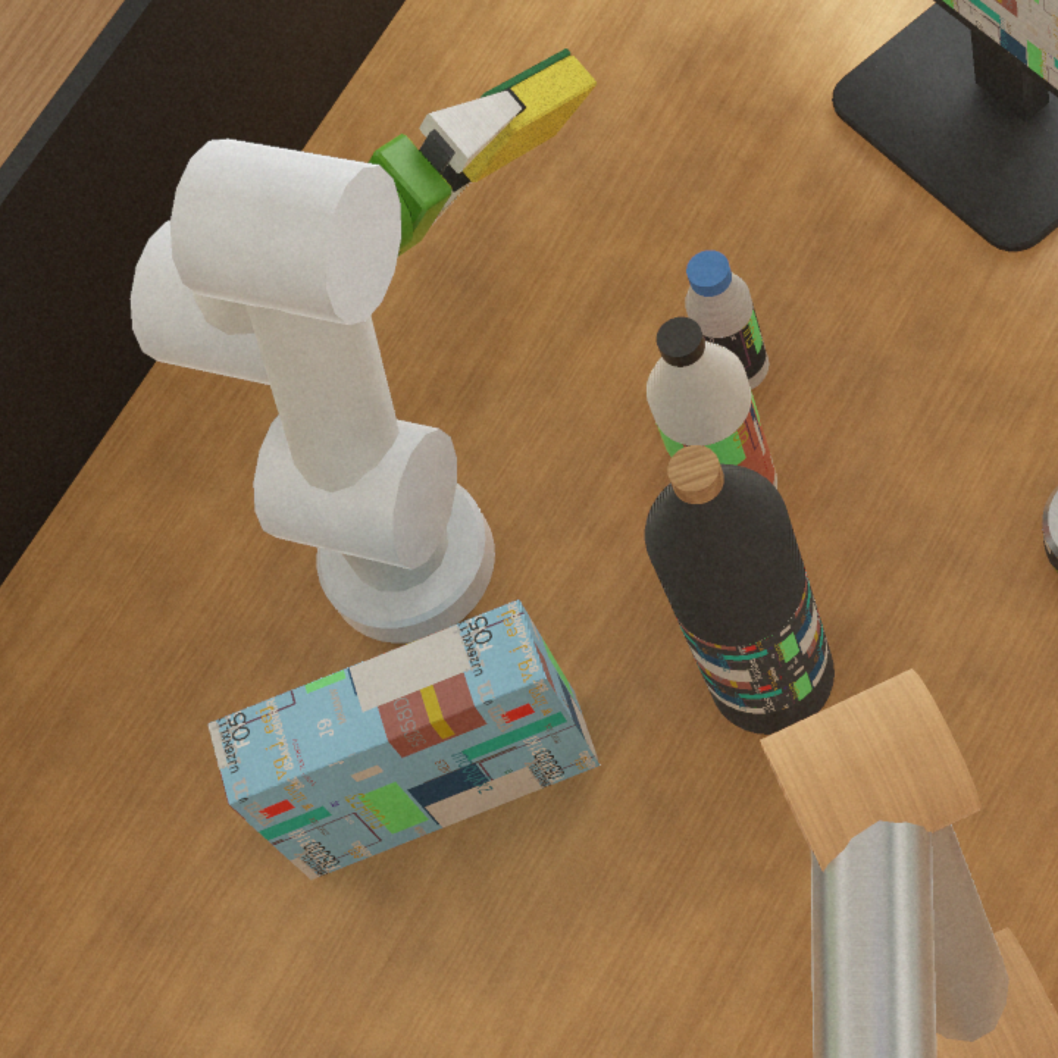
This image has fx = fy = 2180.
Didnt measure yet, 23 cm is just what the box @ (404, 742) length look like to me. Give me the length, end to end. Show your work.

Distance from the camera ≈ 139.6 cm
Edge pixels: (235, 811), (566, 679)
Size in pixels = sqrt((566 - 235)^2 + (811 - 679)^2) = 356 px
True size = distance from the camera * size in pixels / focal length = 139.6 * 356 / 2180 = 22.8 cm
